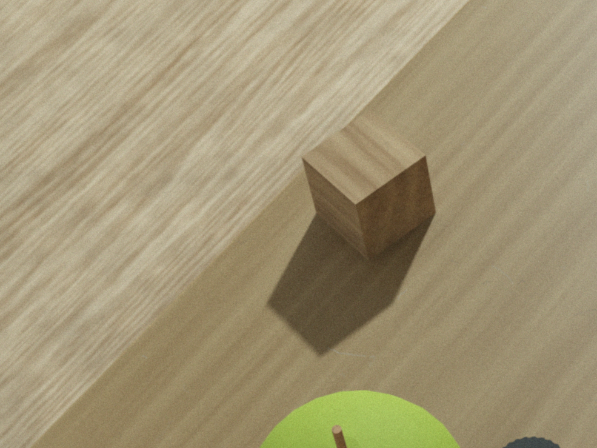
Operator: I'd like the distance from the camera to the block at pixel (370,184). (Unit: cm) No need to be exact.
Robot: 52 cm
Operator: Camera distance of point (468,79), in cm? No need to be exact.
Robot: 58 cm
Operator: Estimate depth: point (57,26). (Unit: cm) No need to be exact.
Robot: 186 cm
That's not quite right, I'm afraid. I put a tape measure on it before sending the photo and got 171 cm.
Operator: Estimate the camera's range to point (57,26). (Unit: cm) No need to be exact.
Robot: 171 cm
